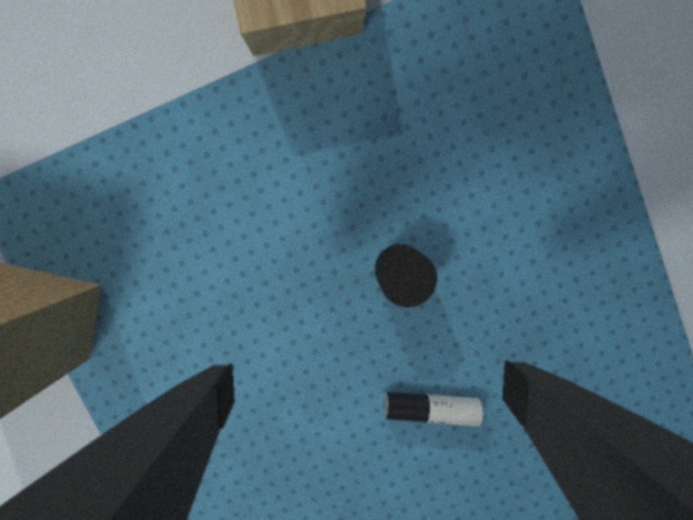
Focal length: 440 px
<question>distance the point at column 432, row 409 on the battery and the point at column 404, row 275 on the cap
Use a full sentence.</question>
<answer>The segment joining the point at column 432, row 409 on the battery and the point at column 404, row 275 on the cap has a length of 3 inches.</answer>
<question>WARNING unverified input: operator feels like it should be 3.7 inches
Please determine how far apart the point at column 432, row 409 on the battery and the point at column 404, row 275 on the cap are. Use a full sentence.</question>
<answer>Taking depth into account, the point at column 432, row 409 on the battery and the point at column 404, row 275 on the cap are 3 inches apart.</answer>
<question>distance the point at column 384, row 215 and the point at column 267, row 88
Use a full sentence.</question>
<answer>The straight-line distance between the point at column 384, row 215 and the point at column 267, row 88 is 3.4 inches.</answer>
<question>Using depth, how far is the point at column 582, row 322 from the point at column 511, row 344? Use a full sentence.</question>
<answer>The distance from the point at column 582, row 322 to the point at column 511, row 344 is 1.5 inches.</answer>
